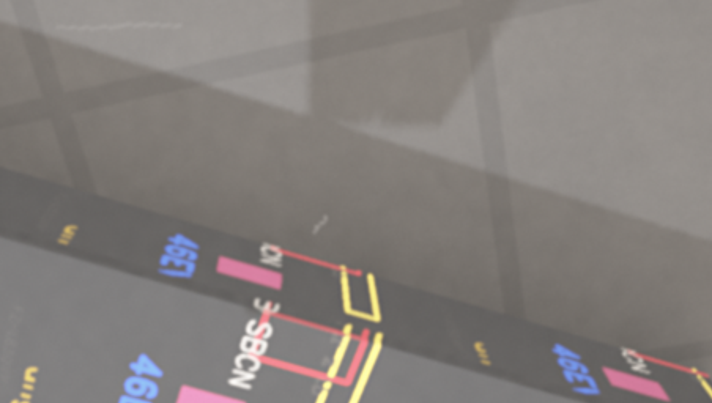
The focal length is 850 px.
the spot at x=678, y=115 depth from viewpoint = 0.12 m
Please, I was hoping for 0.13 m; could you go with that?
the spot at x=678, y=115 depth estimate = 0.12 m
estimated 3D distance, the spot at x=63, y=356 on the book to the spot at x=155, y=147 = 0.03 m
